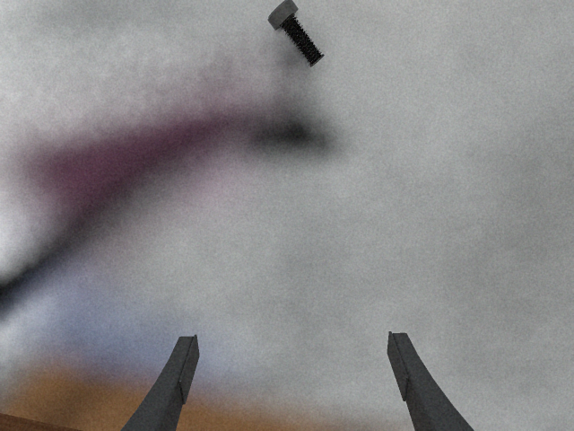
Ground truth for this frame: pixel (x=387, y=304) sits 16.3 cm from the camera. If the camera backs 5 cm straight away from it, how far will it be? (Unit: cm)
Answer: 21.3 cm
